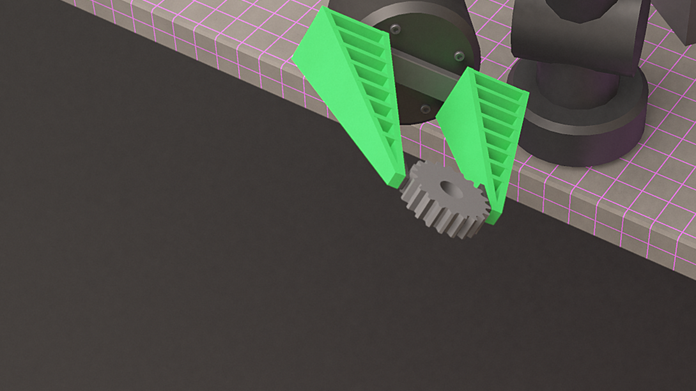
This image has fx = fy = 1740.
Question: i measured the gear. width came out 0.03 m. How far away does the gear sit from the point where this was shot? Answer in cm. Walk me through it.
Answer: Real span: about 3.0 cm, as given
Endpoints: (409, 176), (482, 224)
Span in the image = sqrt((482 - 409)^2 + (224 - 176)^2) = 87 px
Depth = focal length * real span / span in the image = 1740 * 3.0 / 87 = 60.0 cm
